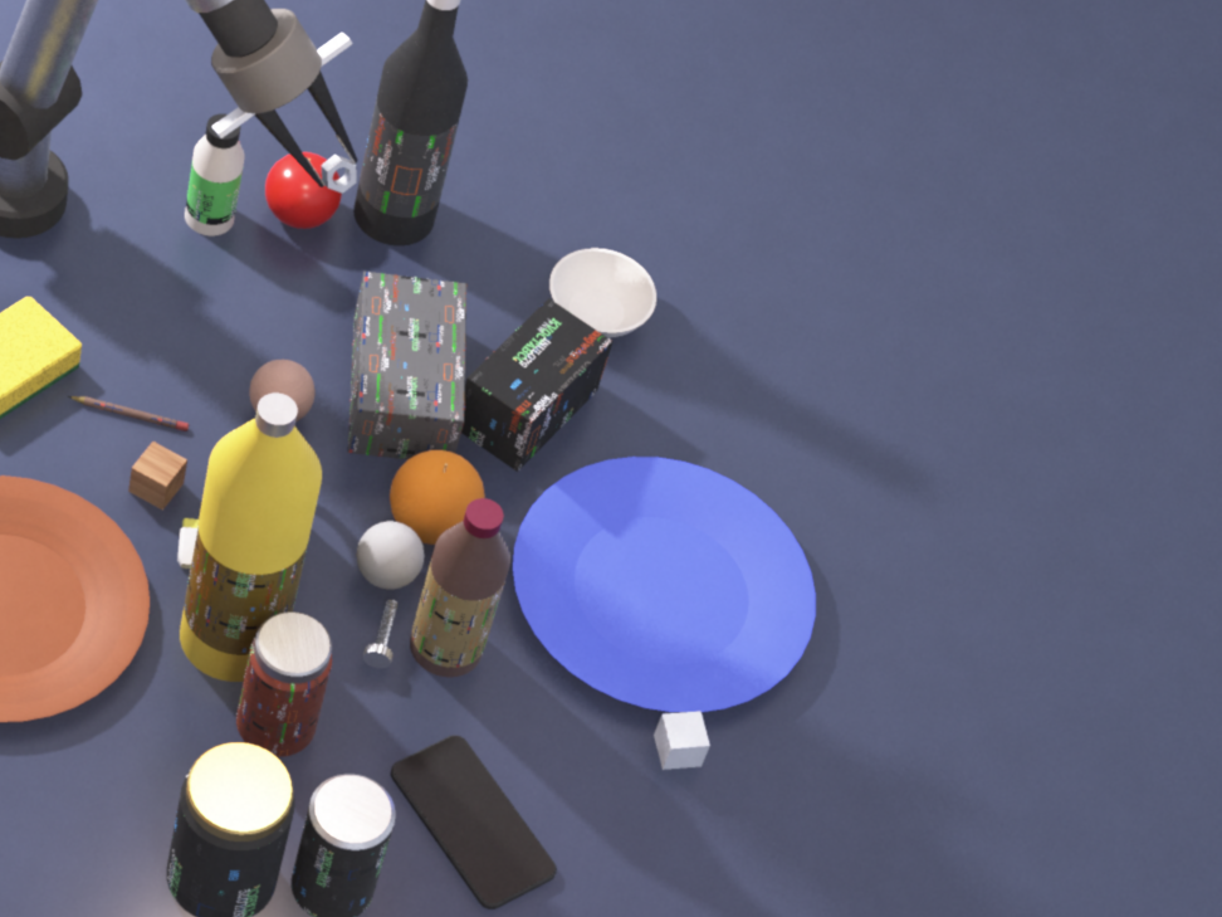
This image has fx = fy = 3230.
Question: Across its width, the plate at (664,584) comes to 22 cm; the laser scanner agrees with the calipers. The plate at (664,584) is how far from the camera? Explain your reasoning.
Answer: Real size ≈ 22.0 cm (given)
Endpoints: (527, 515), (801, 653)
Size in pixels = √((801 - 527)² + (653 - 515)²) = 307 px
Distance from the camera = focal length × real size / size in pixels = 3230 × 22.0 / 307 = 231.5 cm
